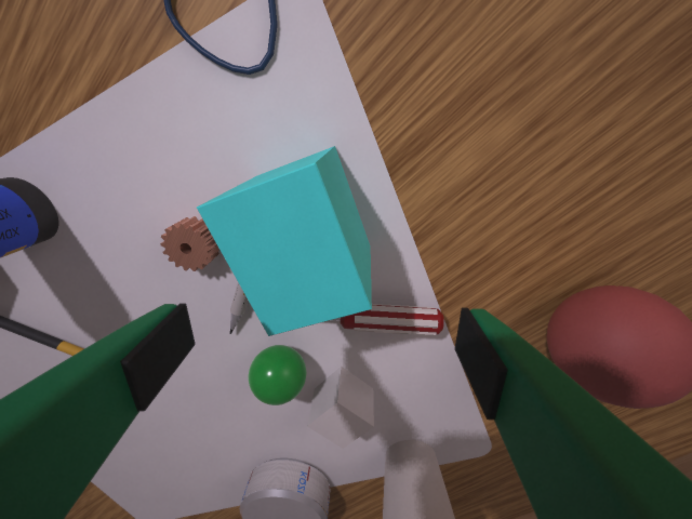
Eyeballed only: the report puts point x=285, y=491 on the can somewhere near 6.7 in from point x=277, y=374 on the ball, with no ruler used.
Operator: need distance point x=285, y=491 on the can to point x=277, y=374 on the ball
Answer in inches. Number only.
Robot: 5.7
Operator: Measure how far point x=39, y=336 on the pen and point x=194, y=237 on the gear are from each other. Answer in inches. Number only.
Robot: 7.2
